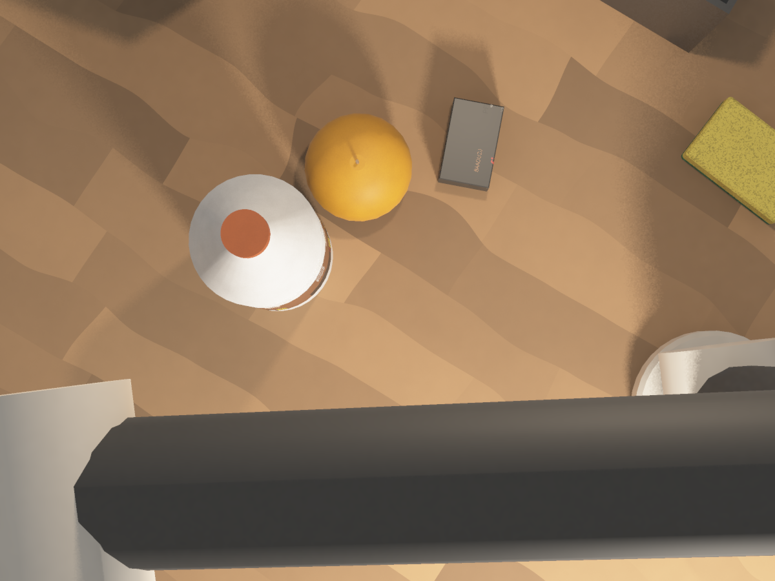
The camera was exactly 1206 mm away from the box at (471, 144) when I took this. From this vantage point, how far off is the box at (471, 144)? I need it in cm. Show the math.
Distance from the camera = 120.6 cm (as stated)
Answer: 120.6 cm
